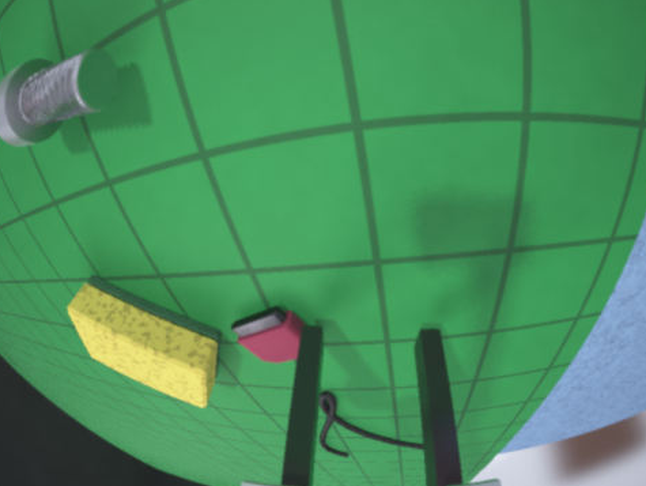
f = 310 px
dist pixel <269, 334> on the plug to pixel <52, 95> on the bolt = 12 cm.
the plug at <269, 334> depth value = 13 cm.
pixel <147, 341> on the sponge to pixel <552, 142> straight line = 19 cm.
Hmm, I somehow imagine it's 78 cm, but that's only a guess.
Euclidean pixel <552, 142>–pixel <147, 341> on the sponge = 19 cm.
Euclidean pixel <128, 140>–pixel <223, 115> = 4 cm.
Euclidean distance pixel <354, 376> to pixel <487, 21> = 18 cm.
